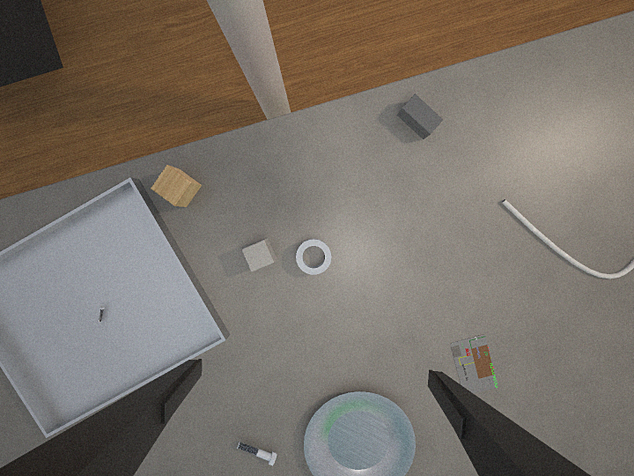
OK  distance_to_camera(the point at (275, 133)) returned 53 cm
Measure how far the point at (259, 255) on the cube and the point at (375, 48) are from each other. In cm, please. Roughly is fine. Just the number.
125
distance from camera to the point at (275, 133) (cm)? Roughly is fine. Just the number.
53
